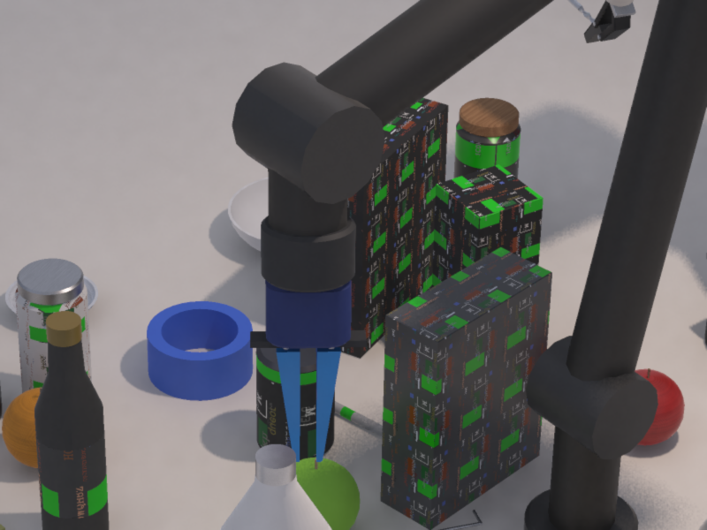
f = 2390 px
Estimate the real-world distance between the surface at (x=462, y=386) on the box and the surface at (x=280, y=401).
I get 0.19 m.
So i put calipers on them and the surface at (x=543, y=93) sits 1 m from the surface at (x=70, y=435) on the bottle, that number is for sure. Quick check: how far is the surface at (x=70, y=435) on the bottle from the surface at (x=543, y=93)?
No need to estimate: it's 1 m.
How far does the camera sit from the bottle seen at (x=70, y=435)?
That's 2.06 m.
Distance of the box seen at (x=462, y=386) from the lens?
Depth: 2.11 m.
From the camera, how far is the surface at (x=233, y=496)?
Depth: 2.2 m.
